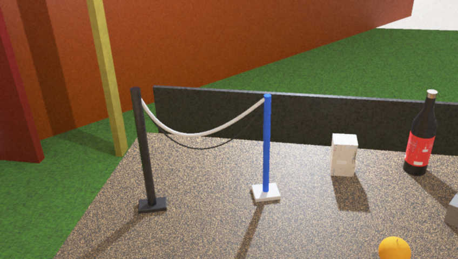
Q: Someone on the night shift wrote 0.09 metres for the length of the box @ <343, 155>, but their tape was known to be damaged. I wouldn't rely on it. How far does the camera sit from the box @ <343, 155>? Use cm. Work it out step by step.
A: True size ≈ 14.3 cm
Edge pixels: (341, 176), (345, 134)
Size in the image = √((345 − 341)² + (176 − 134)²) = 42 px
Focal length ≈ 440 px
Depth = focal length × true size / size in the image = 440 × 14.3 / 42 = 149.8 cm
